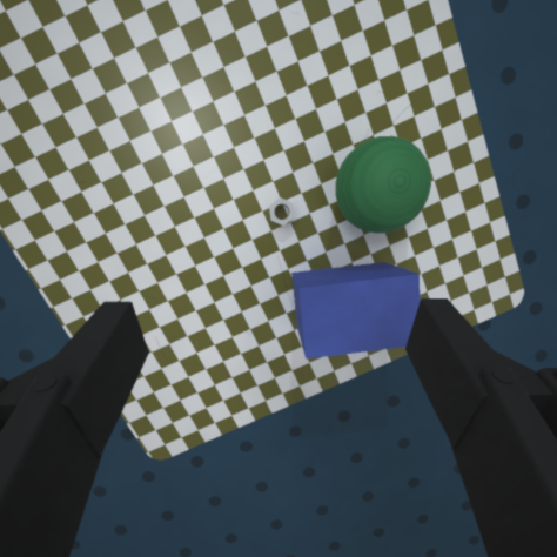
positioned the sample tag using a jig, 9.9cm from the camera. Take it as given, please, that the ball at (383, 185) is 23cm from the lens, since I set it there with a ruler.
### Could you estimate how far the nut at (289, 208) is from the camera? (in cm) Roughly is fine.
29cm

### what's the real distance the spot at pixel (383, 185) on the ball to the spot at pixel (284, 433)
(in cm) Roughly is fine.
28cm

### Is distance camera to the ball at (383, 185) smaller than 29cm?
Yes

